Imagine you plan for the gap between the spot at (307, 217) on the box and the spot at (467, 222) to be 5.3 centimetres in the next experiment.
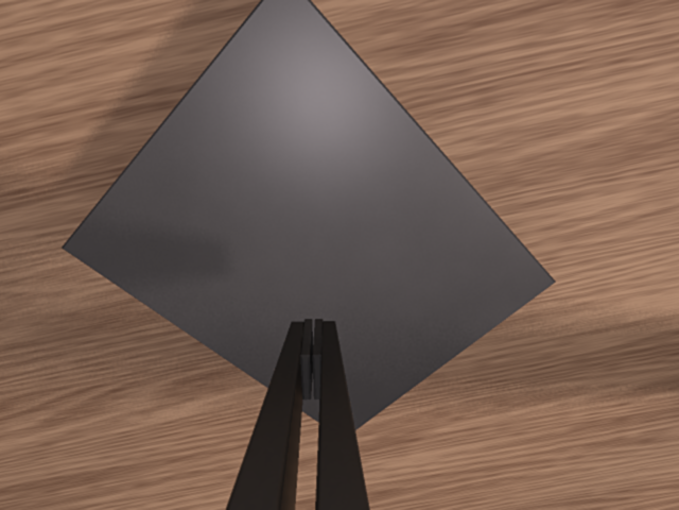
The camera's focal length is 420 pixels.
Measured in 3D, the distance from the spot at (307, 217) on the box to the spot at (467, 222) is 6.1 centimetres.
